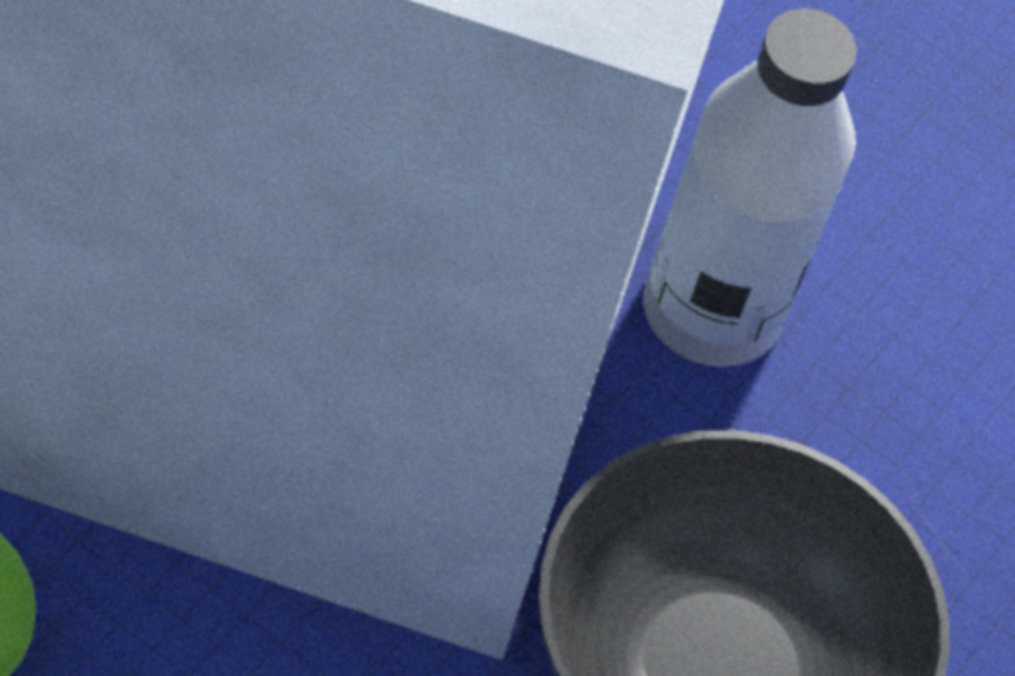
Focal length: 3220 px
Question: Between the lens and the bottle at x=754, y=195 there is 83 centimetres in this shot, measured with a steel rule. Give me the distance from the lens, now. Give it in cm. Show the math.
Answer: Depth = 83.0 cm, as given
No estimate is needed, so the answer is 83.0 cm.
